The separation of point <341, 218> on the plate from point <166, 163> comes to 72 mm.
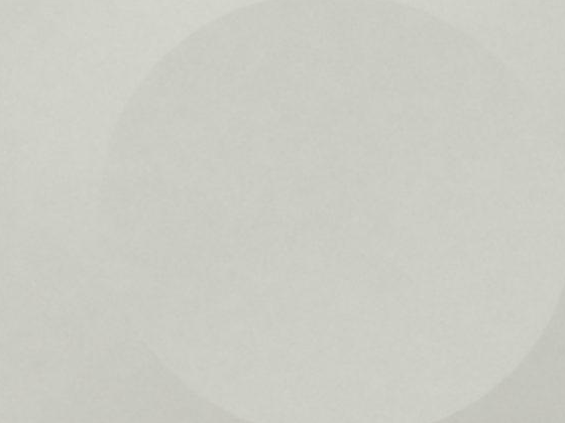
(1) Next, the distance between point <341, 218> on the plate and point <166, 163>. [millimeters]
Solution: 72 mm
